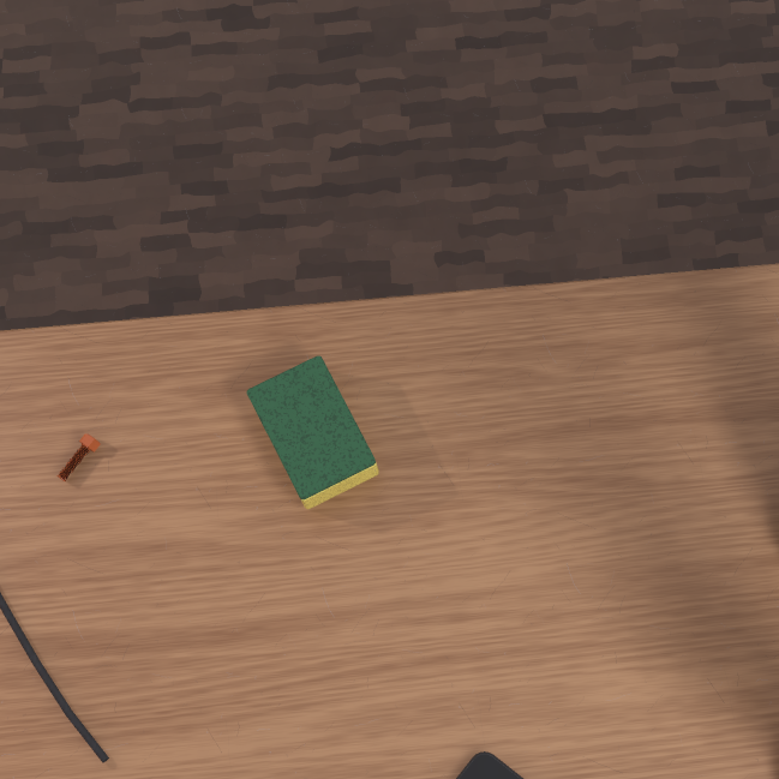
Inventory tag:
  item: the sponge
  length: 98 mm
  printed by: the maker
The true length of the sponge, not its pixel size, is 98 mm.
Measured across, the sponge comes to 58 mm.
